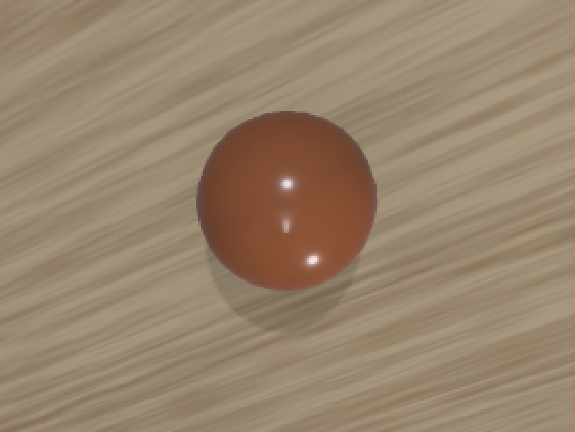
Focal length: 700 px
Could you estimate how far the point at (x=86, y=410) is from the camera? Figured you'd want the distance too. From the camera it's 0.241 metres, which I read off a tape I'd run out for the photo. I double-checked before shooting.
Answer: 0.241 metres, as you mentioned.
